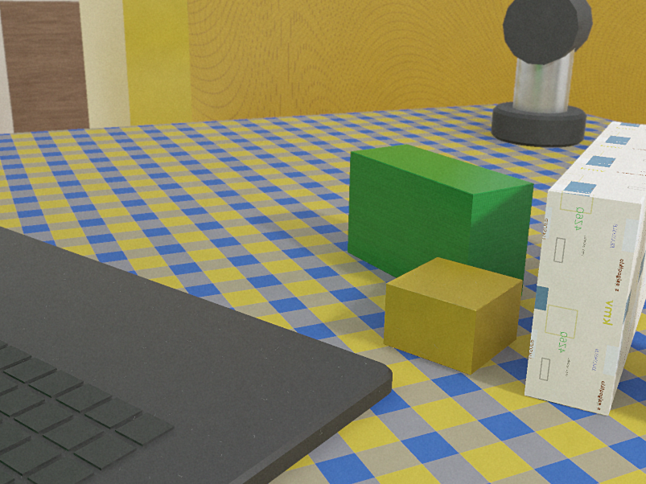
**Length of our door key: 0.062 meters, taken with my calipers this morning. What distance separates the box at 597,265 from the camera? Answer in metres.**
0.329

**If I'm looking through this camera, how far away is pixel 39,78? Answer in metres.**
3.041

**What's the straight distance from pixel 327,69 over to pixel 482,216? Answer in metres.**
4.218

